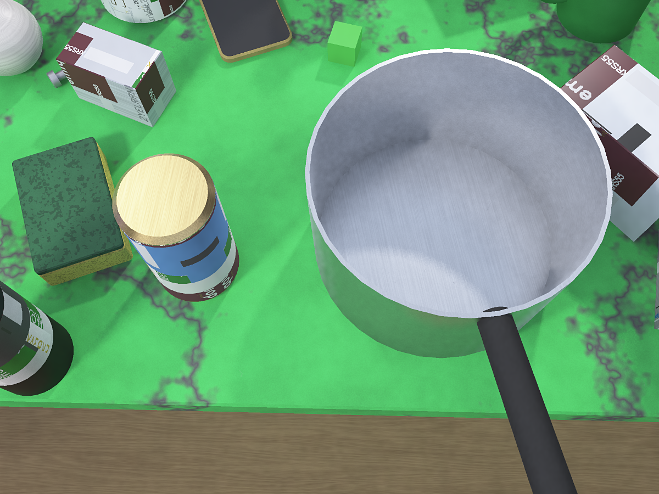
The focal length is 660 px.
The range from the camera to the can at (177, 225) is 41.1 centimeters.
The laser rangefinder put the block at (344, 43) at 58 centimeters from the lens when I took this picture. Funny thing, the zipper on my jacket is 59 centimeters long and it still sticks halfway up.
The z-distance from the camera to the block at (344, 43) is 58 centimeters.
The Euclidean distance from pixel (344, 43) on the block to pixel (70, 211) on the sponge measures 27.2 centimeters.
